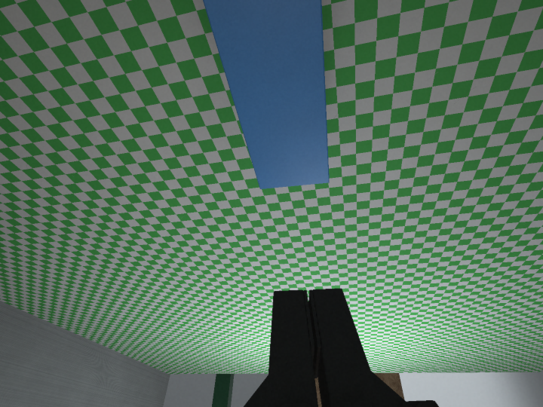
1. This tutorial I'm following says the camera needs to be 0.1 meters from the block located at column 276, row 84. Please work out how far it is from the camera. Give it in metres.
0.15 meters
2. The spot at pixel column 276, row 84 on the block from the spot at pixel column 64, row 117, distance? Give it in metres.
0.17 meters
